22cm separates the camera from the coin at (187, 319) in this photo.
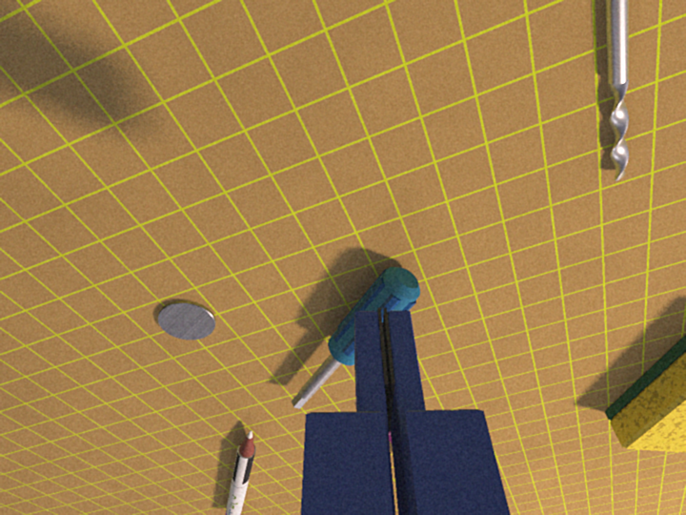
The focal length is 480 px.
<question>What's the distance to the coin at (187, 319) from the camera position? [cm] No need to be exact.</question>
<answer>22cm.</answer>
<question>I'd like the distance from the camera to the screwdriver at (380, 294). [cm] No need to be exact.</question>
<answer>Roughly 20cm.</answer>
